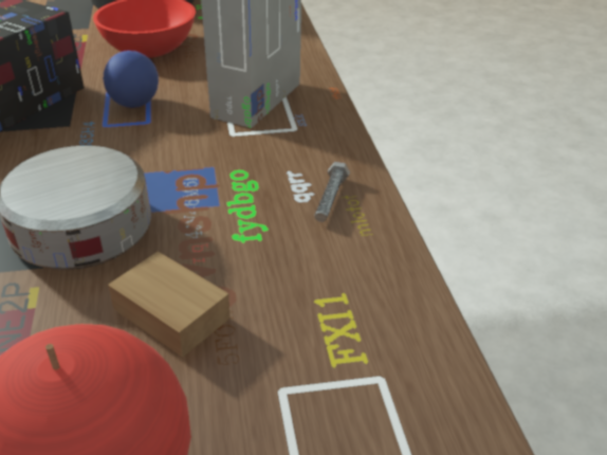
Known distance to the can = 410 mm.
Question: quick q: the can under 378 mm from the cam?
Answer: No

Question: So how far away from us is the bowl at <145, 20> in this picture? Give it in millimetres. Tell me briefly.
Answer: 718 mm.

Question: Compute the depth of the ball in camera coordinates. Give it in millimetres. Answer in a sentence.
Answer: That's 562 mm.

